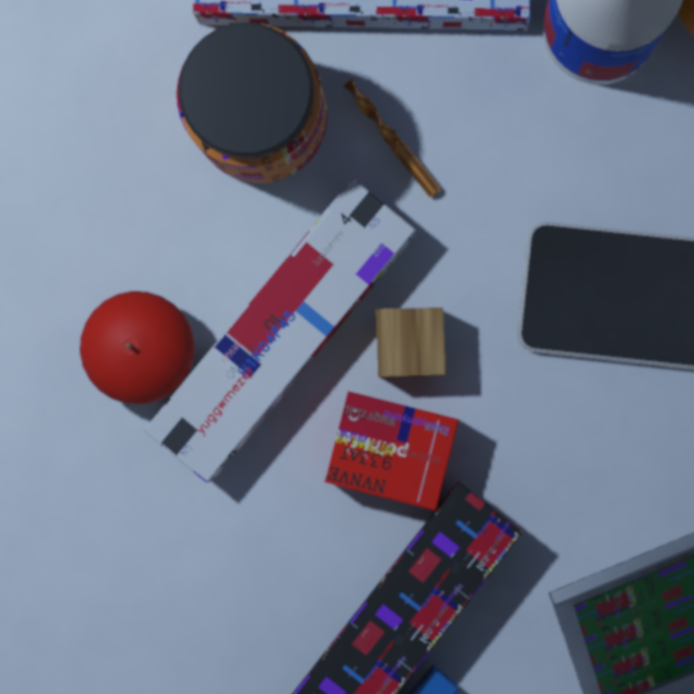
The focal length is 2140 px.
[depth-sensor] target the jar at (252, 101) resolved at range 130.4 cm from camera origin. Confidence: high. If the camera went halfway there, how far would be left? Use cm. That would be 65.2 cm.
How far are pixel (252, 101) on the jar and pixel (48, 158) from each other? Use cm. Straight line: 19.6 cm.
